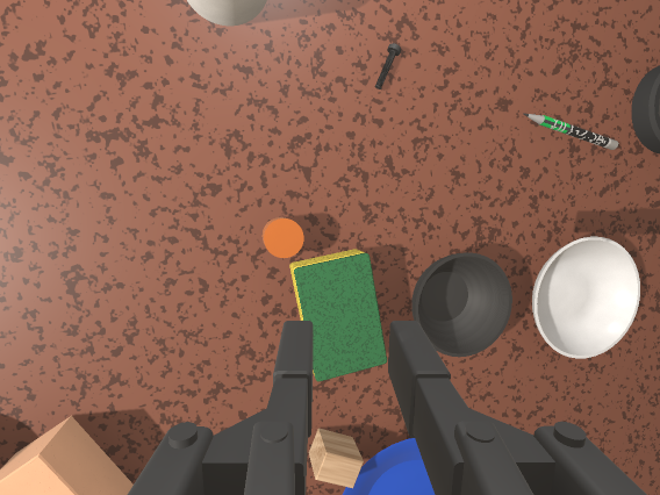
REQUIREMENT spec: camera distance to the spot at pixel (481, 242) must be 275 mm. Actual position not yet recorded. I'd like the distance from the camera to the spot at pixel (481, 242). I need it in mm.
about 373 mm
